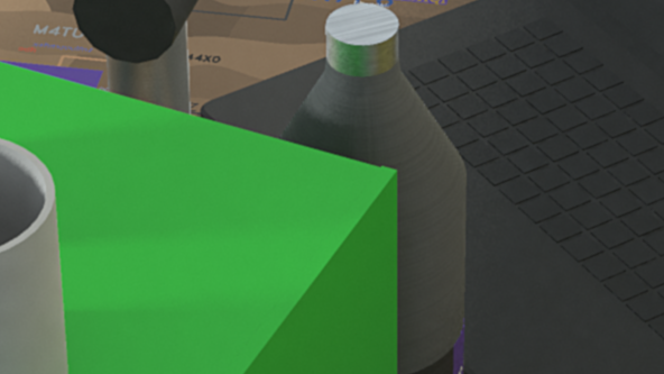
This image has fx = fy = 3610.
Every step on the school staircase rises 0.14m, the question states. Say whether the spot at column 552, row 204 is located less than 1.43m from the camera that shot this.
No.
